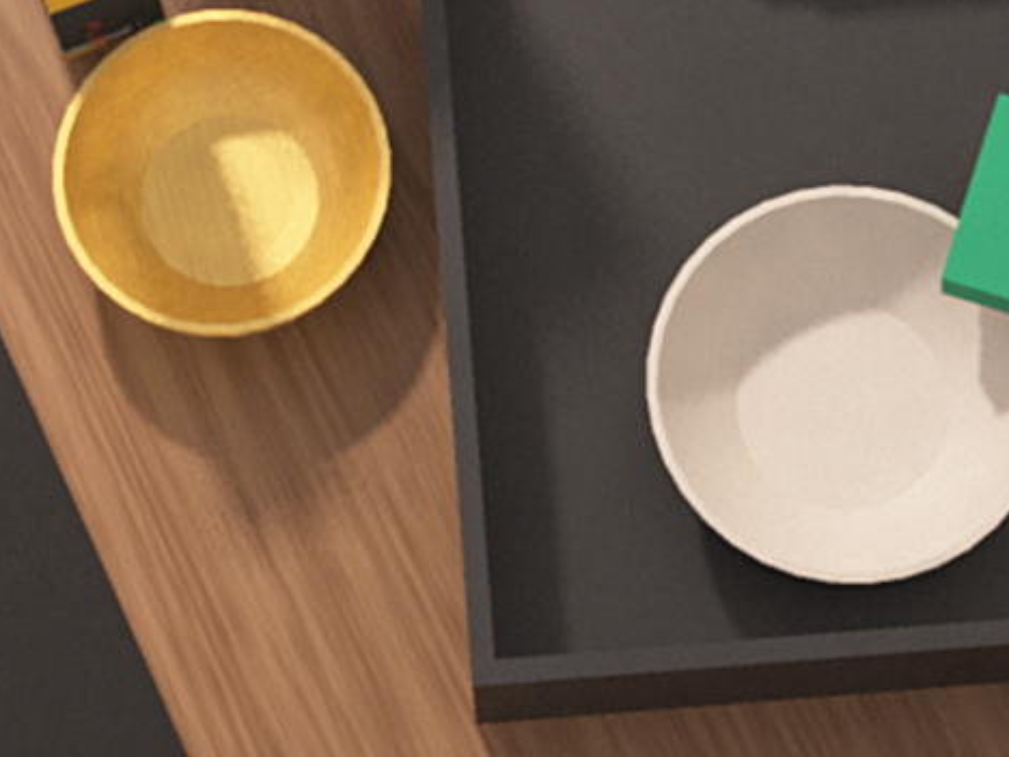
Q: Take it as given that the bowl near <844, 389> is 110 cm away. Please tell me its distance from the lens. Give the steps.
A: Distance from the camera = 110.0 cm (as stated)
There's nothing to calculate: the depth is 110.0 cm.
